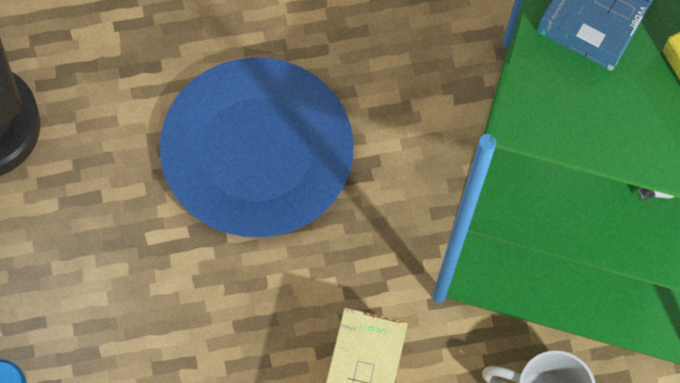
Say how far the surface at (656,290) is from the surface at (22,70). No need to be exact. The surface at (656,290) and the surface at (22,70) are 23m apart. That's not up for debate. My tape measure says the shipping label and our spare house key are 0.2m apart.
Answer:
That 23m doesn't fit this picture. I'd estimate 0.7m.
